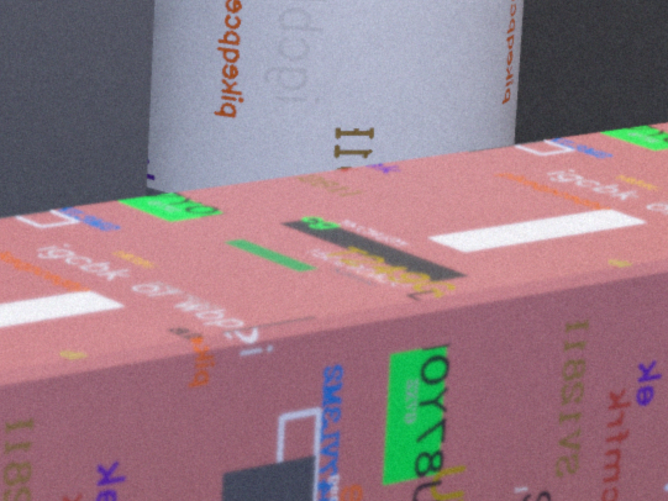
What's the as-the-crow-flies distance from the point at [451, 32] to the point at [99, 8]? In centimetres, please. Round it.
6 centimeters
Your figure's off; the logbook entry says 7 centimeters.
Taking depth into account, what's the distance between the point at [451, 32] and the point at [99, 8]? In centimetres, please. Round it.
7 centimeters
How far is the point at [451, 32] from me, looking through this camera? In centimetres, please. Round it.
62 centimeters
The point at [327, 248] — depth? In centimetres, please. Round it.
41 centimeters
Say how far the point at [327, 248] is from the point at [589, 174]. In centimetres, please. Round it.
4 centimeters
